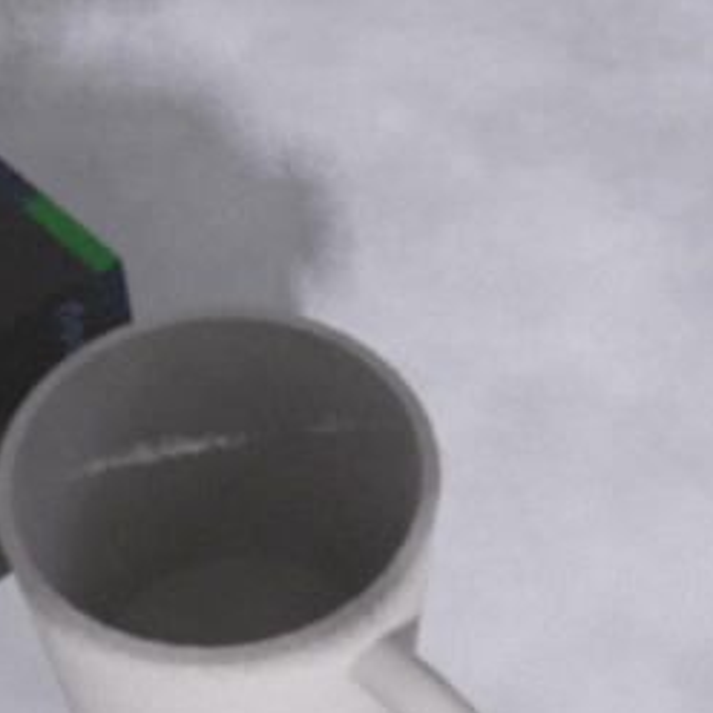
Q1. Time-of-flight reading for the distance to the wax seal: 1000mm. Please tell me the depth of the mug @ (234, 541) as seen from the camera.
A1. about 265mm

